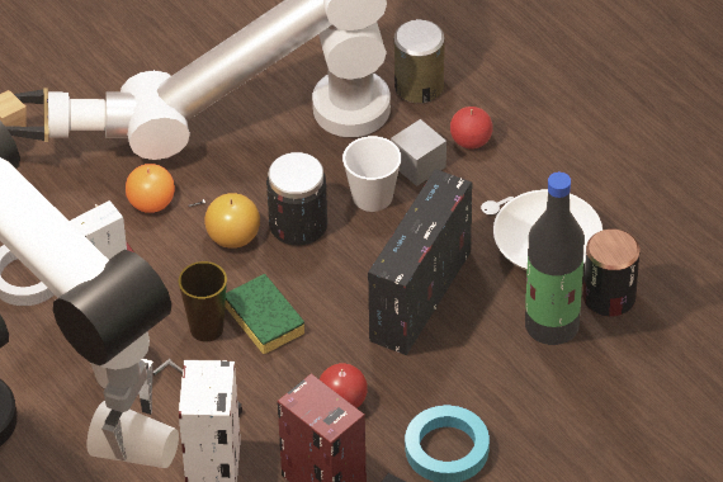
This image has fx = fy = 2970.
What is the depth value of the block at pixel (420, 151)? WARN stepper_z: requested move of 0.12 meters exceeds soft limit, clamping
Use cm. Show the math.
True size ≈ 7.4 cm
Edge pixels: (399, 164), (442, 137)
Size in pixels = √((442 - 399)² + (164 - 137)²) = 51 px
Depth = focal length · true size / size in pixels = 2970 · 7.4 / 51 = 430.9 cm
